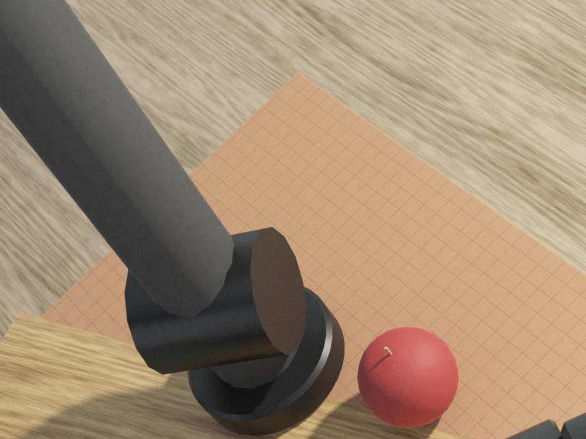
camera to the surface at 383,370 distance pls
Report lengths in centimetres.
about 124.6 centimetres
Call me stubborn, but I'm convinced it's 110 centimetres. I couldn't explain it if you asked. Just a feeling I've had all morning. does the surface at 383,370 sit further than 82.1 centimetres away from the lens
yes
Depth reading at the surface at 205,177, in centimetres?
about 156.4 centimetres
